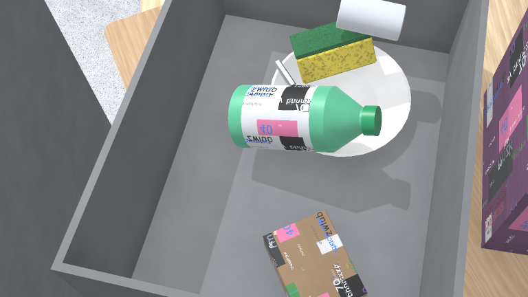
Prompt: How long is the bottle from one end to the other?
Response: 6.1in, roughly.

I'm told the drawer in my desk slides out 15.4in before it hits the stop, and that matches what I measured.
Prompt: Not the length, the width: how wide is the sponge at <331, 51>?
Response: Close to 3.3in.

